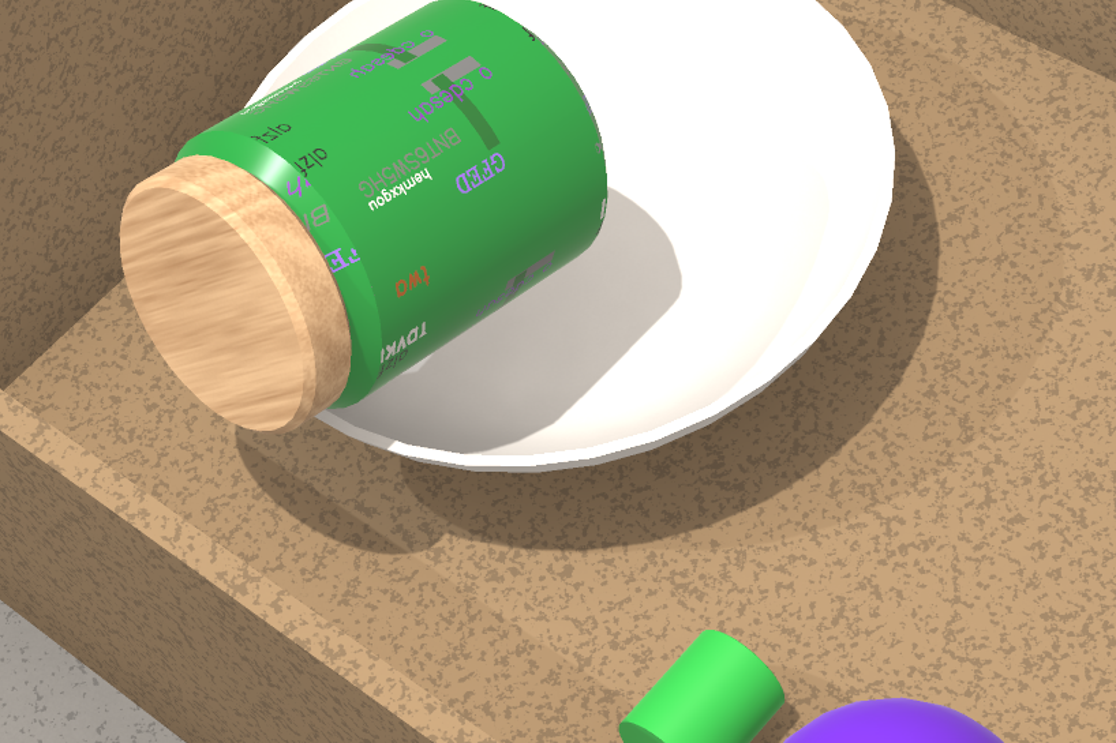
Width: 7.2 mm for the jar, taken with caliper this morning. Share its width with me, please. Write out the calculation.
7.2 mm can't be right, so I'll go by the picture.
Distance from the camera ≈ 69.8 cm
Edge pixels: (288, 84), (444, 344)
Apparent size = √((444 - 288)² + (344 - 84)²) = 303 px
Focal length ≈ 2970 px
Real size = distance from the camera × apparent size / focal length = 69.8 × 303 / 2970 = 7.1 cm
